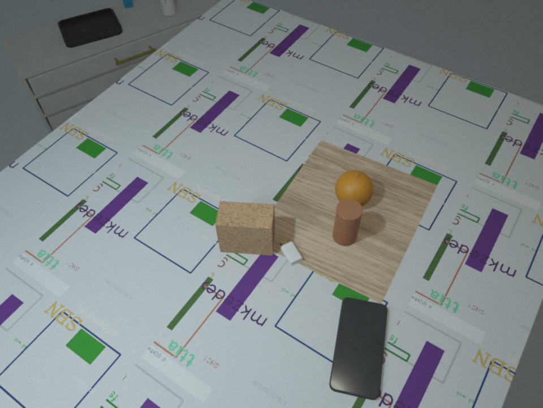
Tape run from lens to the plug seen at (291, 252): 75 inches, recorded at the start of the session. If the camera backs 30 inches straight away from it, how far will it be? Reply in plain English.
It works out to 105 inches.
